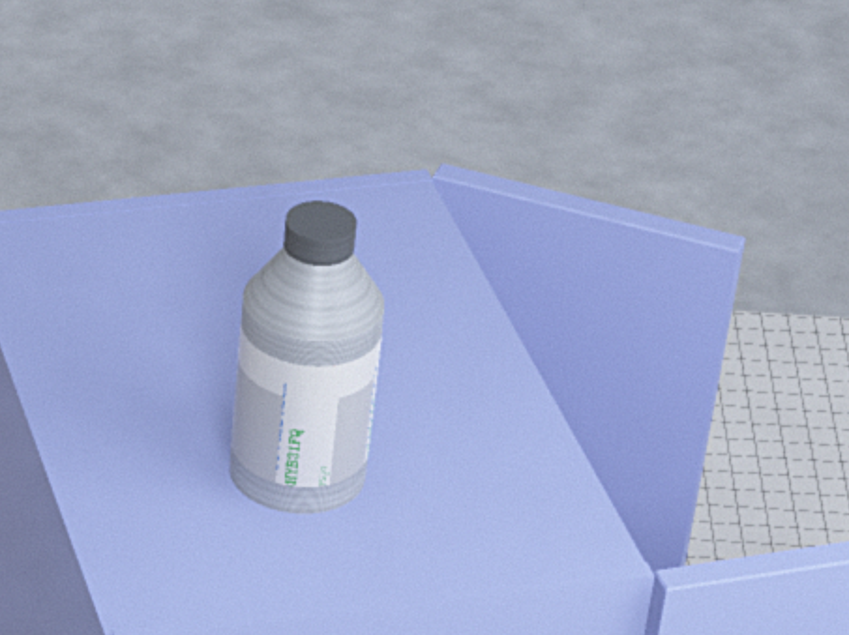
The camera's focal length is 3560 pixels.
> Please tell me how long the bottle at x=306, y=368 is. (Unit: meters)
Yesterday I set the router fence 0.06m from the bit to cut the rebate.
0.14m
